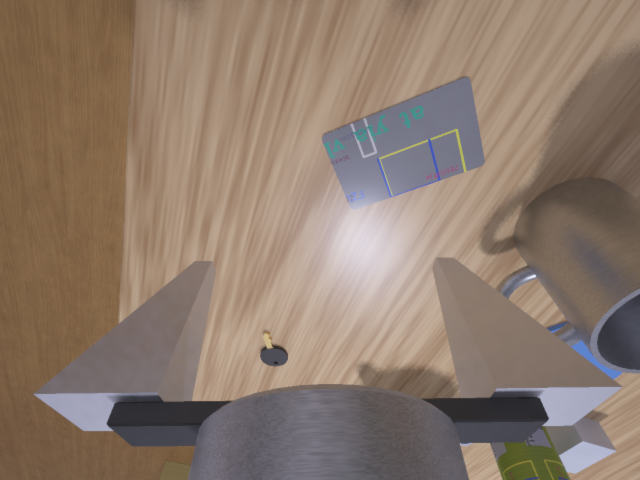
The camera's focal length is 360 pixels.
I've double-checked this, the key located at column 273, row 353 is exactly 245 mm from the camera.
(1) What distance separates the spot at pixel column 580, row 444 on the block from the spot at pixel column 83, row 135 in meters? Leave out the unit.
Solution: 1.011
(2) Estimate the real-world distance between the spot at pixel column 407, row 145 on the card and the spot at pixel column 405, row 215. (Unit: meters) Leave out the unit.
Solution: 0.037
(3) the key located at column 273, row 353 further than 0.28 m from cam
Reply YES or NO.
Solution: NO
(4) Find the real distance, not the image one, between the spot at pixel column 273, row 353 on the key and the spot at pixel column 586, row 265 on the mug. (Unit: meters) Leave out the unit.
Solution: 0.186
